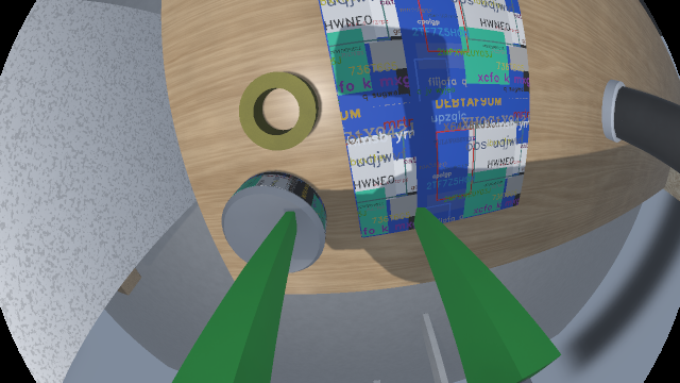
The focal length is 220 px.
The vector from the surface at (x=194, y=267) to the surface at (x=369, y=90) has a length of 148.4cm.
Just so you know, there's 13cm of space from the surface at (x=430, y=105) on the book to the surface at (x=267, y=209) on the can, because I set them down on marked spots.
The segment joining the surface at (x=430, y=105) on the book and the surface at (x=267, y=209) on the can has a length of 13cm.
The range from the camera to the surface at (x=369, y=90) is 13.2cm.
